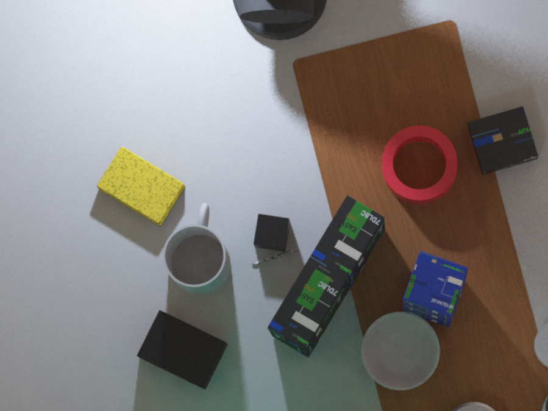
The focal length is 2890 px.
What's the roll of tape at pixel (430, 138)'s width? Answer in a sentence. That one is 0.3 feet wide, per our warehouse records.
I'll go with the given 0.3 feet.
